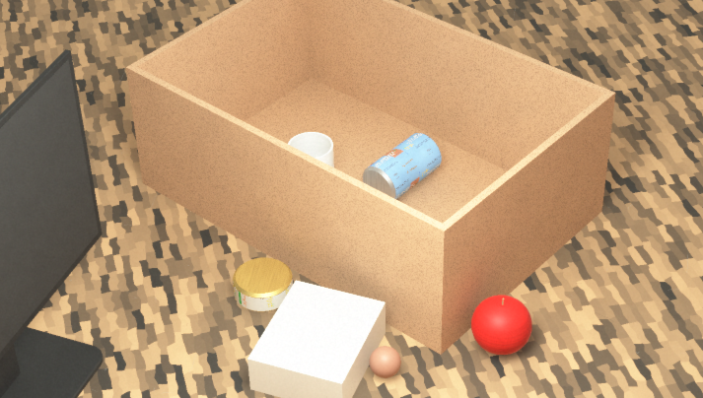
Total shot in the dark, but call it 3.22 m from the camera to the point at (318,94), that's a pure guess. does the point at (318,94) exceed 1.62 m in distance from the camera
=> yes
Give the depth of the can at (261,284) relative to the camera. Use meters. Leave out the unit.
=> 1.99
